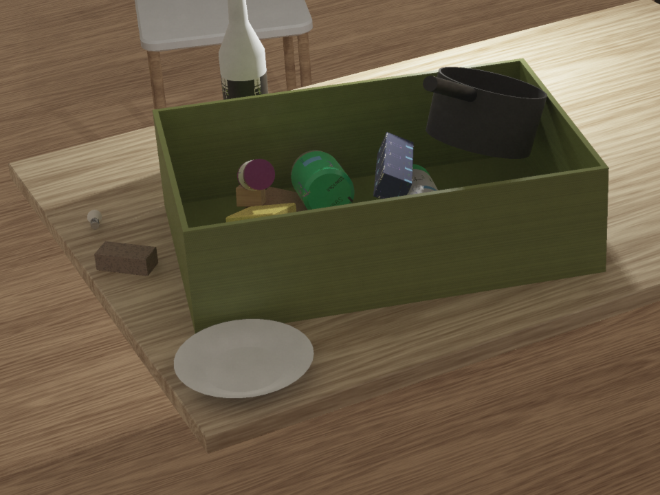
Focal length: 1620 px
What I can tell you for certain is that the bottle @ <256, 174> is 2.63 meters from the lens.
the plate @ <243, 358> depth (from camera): 2.41 meters
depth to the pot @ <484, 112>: 2.62 meters
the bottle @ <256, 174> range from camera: 2.63 meters
